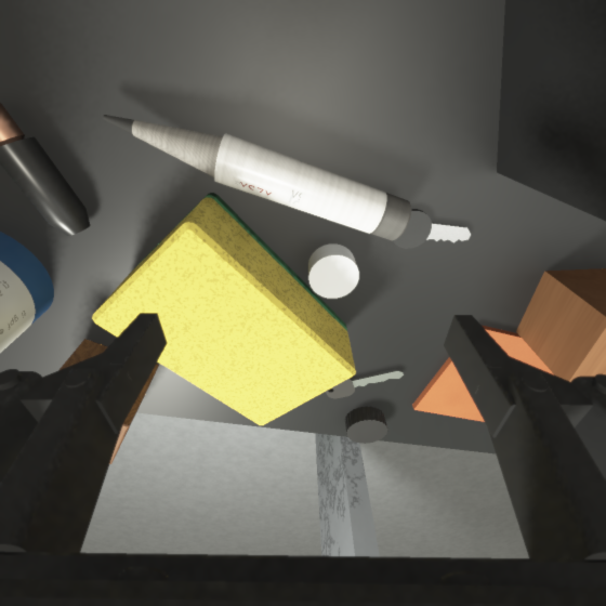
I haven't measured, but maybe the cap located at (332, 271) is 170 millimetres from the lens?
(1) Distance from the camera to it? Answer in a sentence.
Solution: Seen from the camera, the cap located at (332, 271) lies at a depth of 146 millimetres.
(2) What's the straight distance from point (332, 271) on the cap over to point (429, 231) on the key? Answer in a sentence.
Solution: The Euclidean distance from point (332, 271) on the cap to point (429, 231) on the key measures 49 millimetres.
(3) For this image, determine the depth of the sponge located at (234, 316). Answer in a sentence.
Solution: The sponge located at (234, 316) is at a depth of 128 millimetres.
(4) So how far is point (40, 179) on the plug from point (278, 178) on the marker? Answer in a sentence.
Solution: The vector from point (40, 179) on the plug to point (278, 178) on the marker has a length of 92 millimetres.
